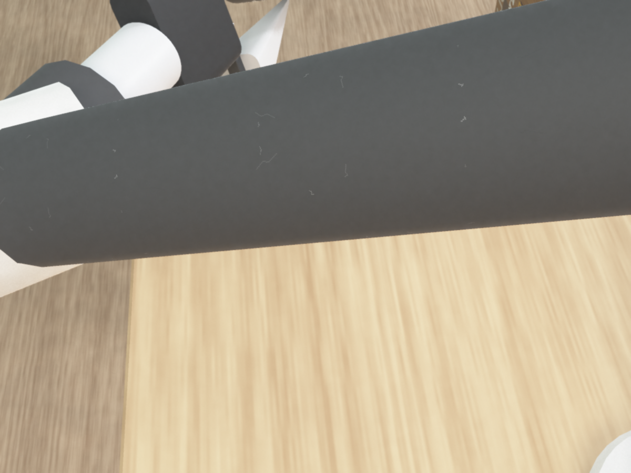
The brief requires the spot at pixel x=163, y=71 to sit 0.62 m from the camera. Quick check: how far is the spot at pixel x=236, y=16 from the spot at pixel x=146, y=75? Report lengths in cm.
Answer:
about 155 cm
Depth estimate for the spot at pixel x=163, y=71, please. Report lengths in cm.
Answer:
about 48.9 cm
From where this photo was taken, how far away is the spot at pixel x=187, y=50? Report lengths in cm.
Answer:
about 51.7 cm
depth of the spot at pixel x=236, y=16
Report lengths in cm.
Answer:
about 197.7 cm
